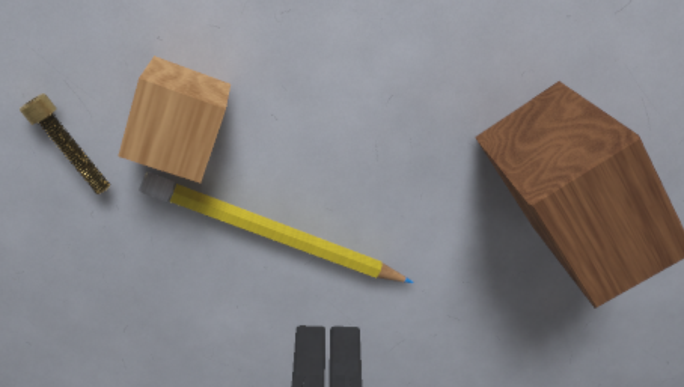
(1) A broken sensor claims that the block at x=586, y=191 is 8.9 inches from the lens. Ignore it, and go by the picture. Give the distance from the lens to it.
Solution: 8.7 inches.
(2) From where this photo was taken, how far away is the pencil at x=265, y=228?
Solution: 11.1 inches.
